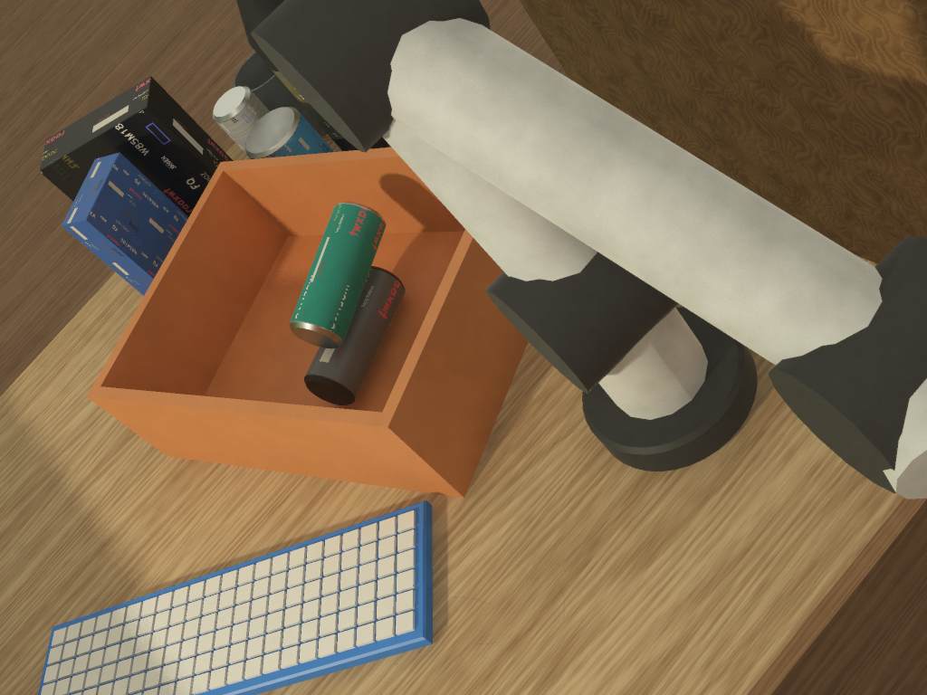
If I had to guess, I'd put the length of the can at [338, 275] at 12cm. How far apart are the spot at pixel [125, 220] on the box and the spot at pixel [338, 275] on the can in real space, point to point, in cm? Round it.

About 33cm

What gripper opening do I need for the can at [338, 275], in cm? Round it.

About 5cm

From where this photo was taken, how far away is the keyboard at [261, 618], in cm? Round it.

About 108cm

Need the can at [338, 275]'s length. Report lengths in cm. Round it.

About 14cm

